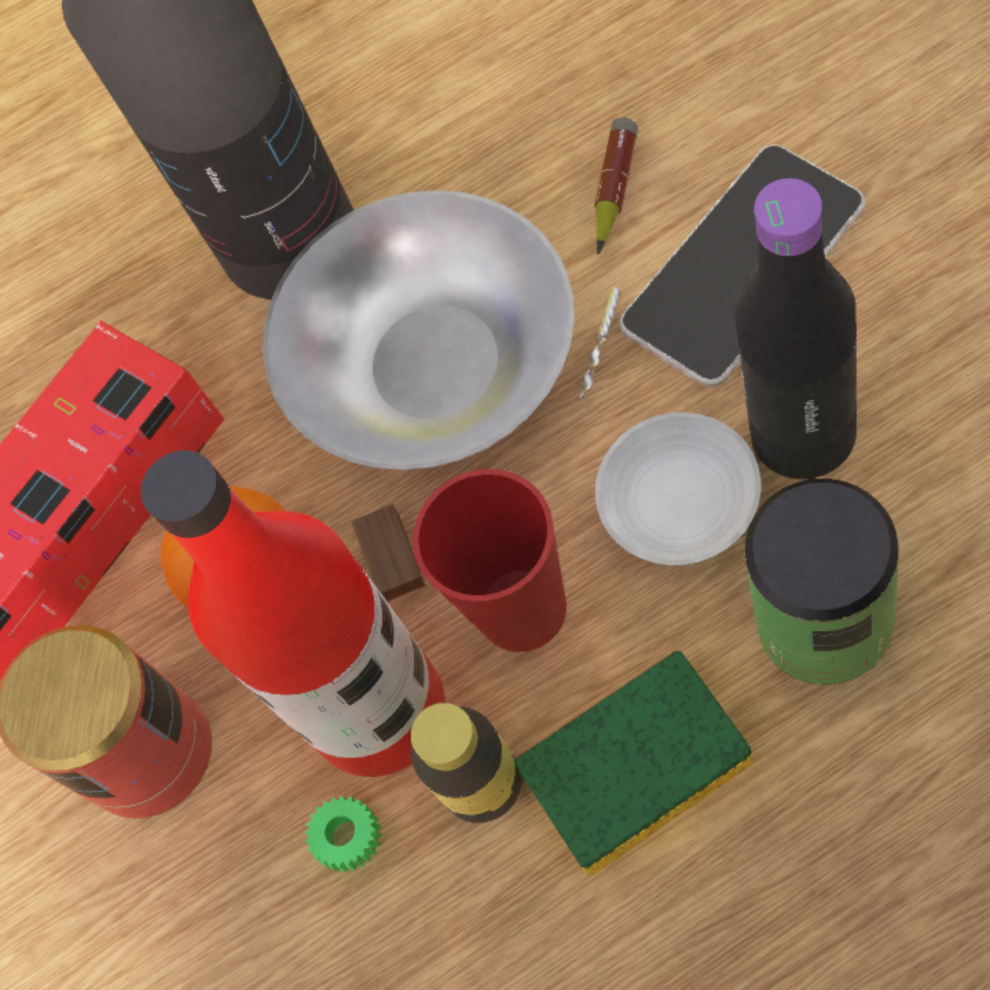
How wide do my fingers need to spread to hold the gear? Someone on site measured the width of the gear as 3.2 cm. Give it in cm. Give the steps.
Physical size ≈ 3.2 cm (given)
There's nothing to calculate: the width is 3.2 cm.
